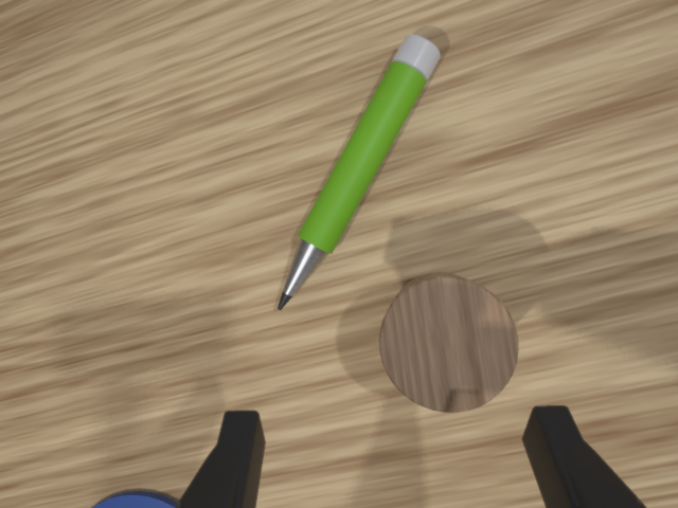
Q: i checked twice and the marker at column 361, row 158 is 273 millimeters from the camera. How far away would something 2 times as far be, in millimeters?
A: 546 millimeters
